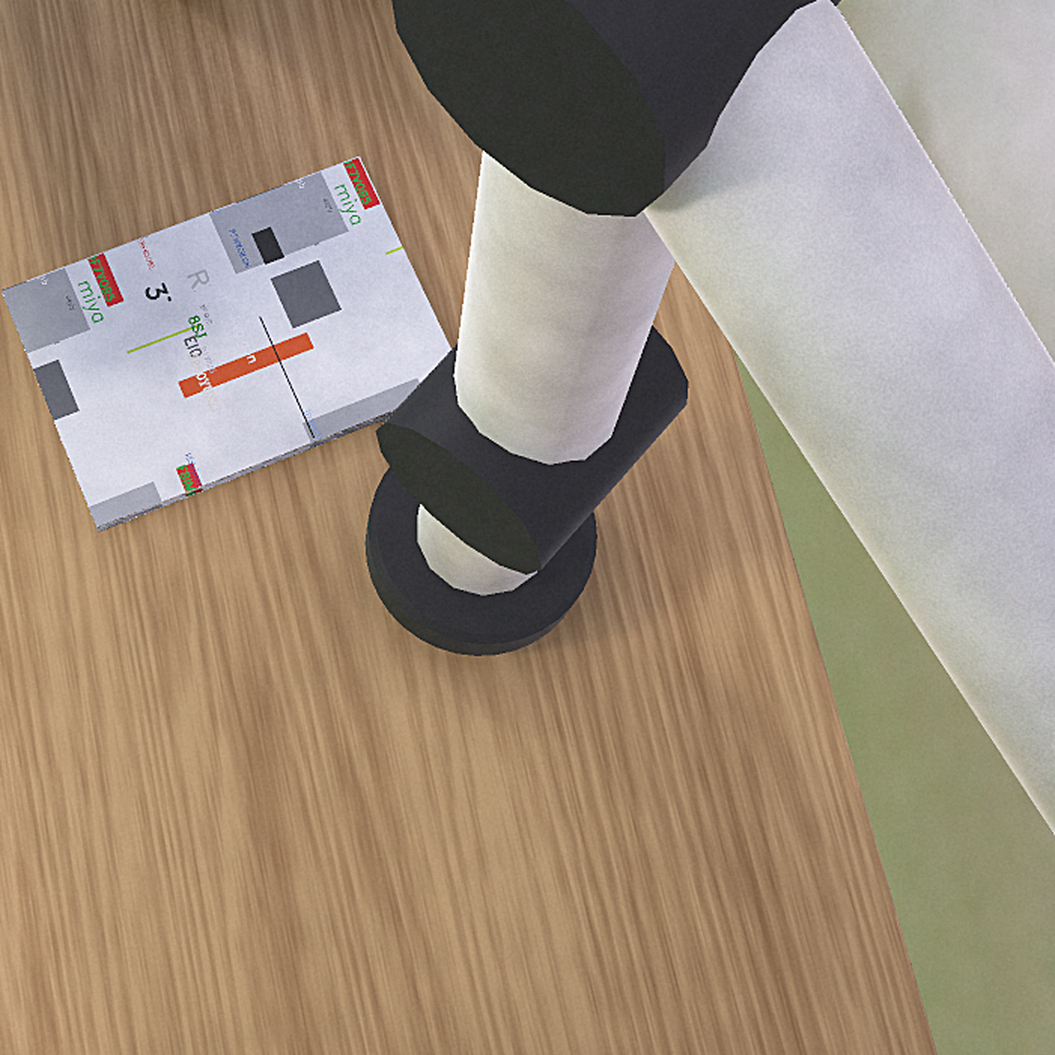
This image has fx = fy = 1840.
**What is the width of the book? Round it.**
Roughly 14 cm.

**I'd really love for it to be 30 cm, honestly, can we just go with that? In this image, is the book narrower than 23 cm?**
yes

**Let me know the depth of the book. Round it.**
It's 94 cm away.

